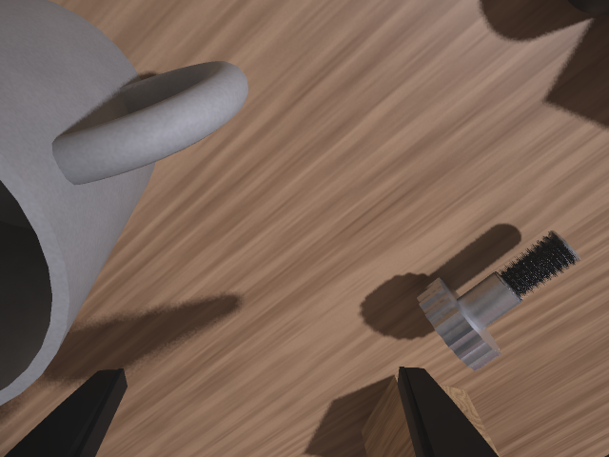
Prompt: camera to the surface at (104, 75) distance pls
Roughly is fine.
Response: The surface at (104, 75) sits about 12 cm away.

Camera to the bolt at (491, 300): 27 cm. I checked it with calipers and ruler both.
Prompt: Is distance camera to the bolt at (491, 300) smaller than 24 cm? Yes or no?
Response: No.

